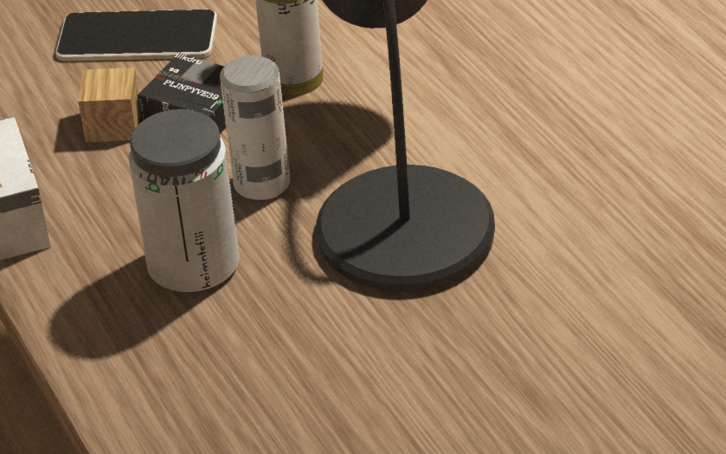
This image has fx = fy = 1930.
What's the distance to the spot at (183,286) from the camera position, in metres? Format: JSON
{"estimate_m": 1.69}
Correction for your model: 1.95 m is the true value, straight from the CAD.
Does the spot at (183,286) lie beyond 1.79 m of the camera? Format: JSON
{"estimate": true}
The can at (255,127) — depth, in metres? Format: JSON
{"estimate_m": 1.99}
